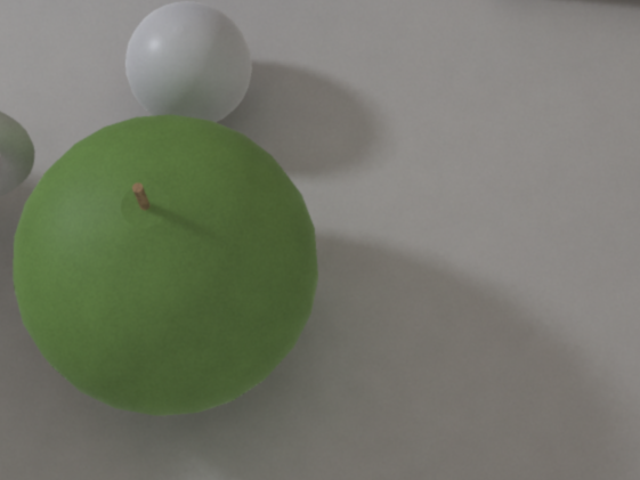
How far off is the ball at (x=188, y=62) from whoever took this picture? I'd estimate 0.343 meters.
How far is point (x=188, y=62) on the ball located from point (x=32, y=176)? approx 0.069 meters
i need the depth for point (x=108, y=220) It's roughly 0.28 meters from the lens.
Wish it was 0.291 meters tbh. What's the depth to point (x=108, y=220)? Approximately 0.28 meters.
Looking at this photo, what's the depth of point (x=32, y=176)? Approximately 0.371 meters.
